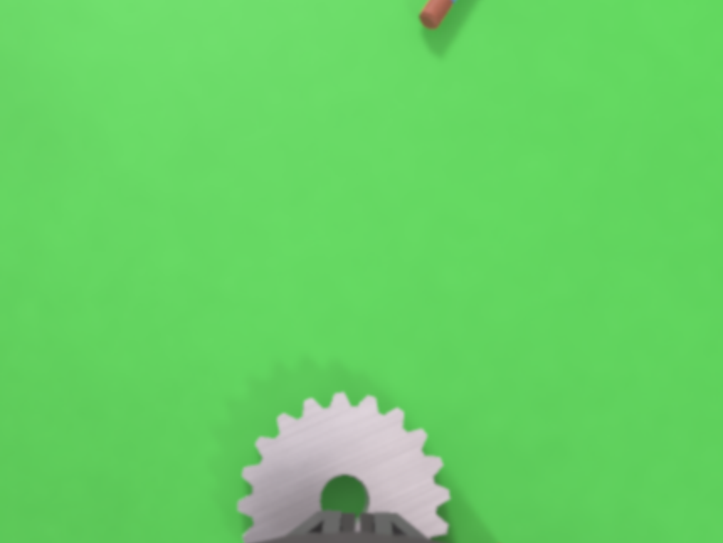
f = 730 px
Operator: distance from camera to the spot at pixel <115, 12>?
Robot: 230 mm
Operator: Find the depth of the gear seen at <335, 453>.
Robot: 192 mm
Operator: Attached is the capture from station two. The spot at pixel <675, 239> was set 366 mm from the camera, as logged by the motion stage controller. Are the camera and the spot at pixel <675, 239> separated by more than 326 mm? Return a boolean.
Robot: True
